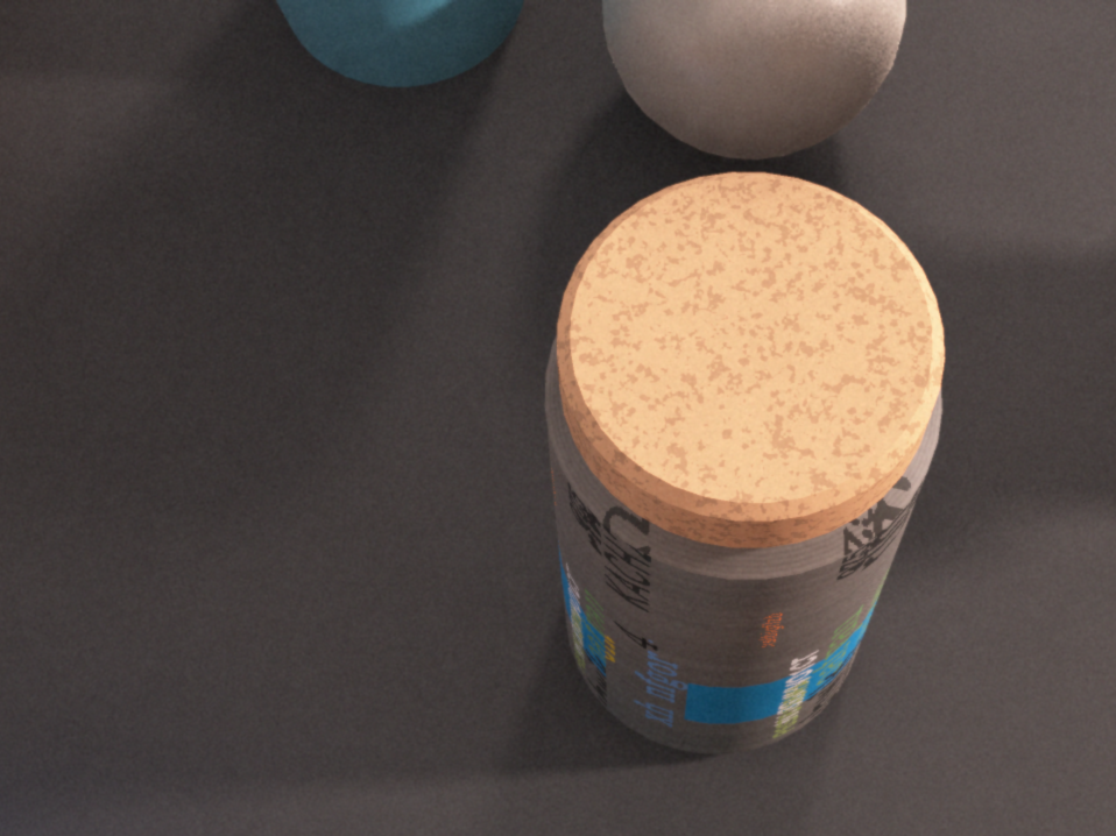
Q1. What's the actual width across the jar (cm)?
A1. 5.7

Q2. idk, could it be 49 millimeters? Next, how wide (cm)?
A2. 5.7

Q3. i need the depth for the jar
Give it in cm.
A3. 26.8

